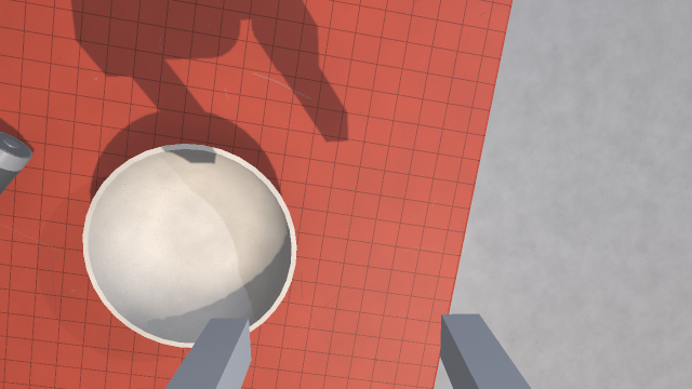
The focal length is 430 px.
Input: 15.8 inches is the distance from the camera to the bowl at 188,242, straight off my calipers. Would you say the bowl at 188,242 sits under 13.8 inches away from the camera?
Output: No
